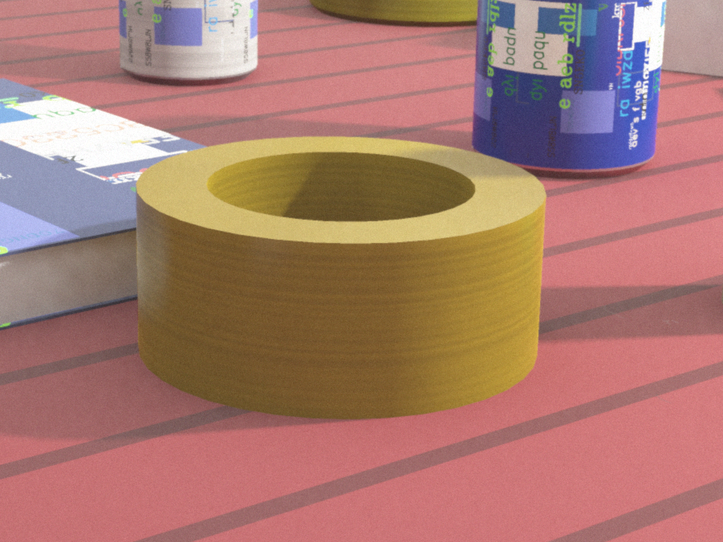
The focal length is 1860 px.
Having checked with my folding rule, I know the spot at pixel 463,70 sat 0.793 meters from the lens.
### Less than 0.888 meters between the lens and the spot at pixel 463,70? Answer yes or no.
yes

